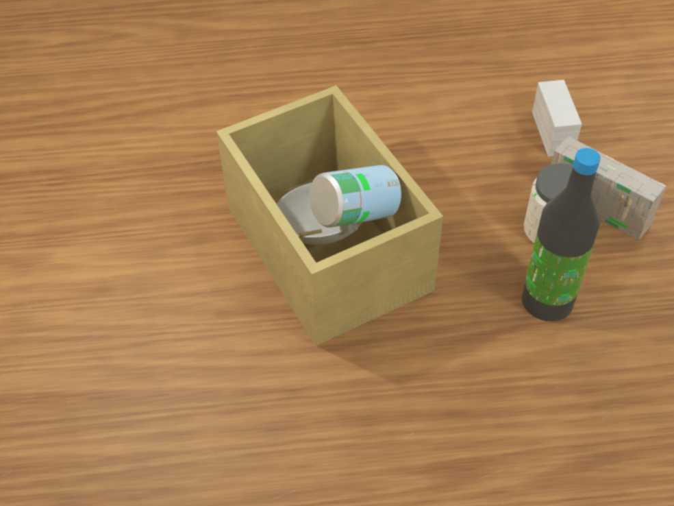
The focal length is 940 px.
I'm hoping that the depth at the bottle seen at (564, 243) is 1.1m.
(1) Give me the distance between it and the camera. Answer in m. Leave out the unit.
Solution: 1.24
